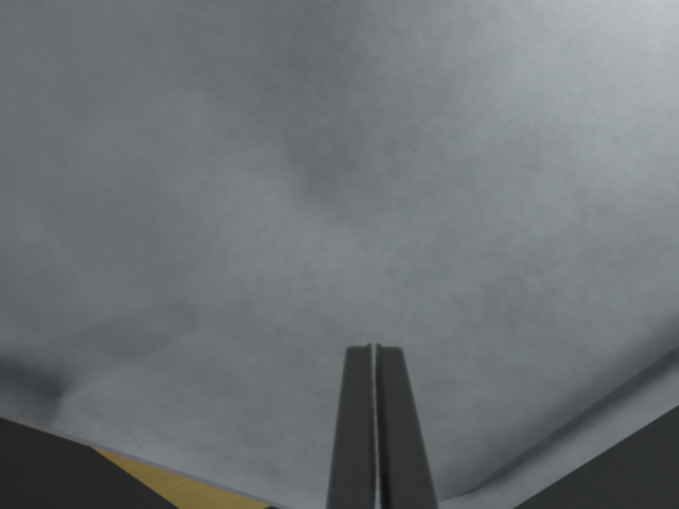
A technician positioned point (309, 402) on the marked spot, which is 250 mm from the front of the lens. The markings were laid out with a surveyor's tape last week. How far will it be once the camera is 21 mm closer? 229 mm.
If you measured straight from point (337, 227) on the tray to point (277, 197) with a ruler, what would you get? 27 mm.
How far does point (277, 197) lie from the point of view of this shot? 183 mm.
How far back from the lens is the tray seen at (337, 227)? 191 mm.
